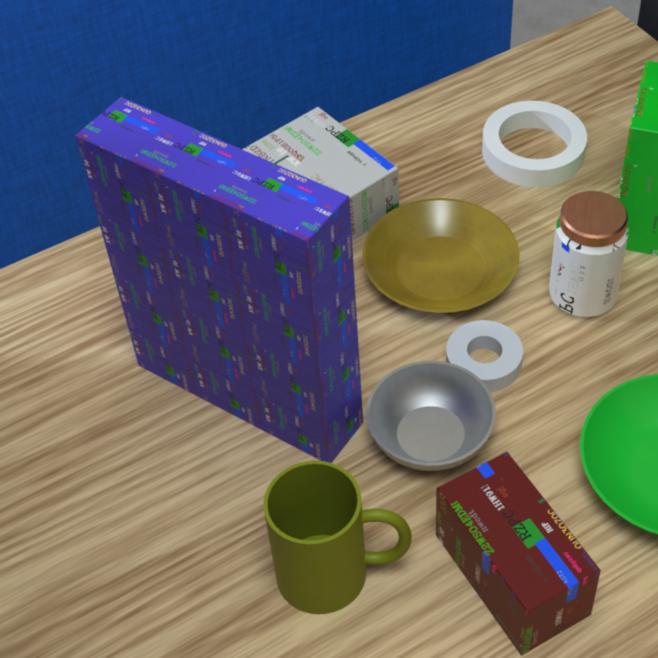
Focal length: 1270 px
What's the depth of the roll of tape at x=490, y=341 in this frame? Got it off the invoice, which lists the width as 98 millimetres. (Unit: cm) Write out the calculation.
True size ~ 9.8 cm, as given
Opposite edges: (456, 330), (519, 373)
Apparent size = sqrt((519 - 456)**2 + (373 - 330)**2) = 76 px
Distance = focal length * true size / apparent size = 1270 * 9.8 / 76 = 163.8 cm
